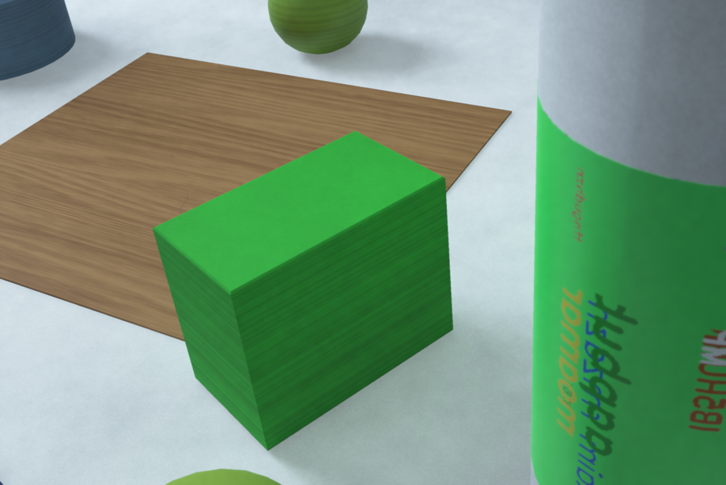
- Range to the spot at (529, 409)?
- 31.3 cm, roughly.
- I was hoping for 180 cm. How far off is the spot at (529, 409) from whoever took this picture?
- It's 31.3 cm away.
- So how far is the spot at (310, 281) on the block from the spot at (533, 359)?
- It's about 8.8 cm.
